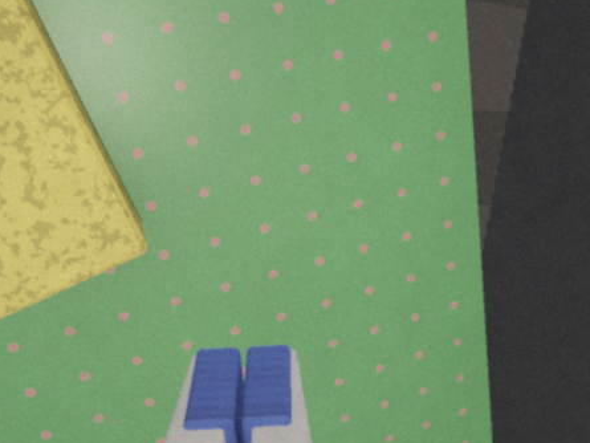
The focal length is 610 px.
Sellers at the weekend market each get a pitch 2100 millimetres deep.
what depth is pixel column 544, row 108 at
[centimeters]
The camera sees pixel column 544, row 108 at a depth of 68.6 cm.

